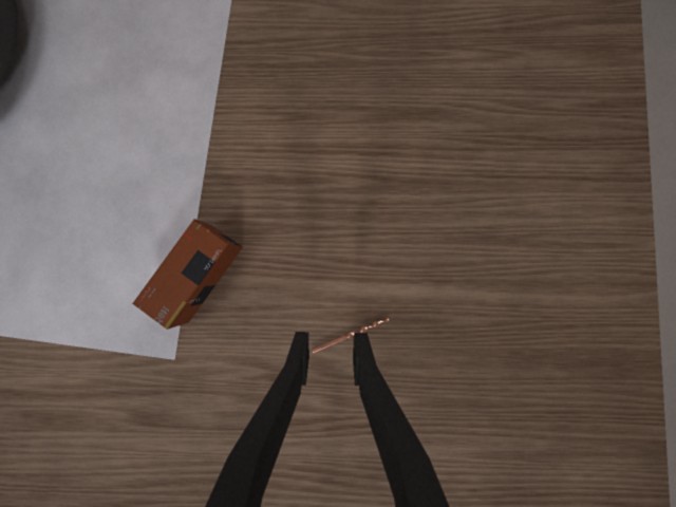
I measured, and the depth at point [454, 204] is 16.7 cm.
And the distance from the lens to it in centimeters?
I'll go with the given 16.7 cm.
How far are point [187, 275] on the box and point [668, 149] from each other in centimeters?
Straight line: 107.3 cm.
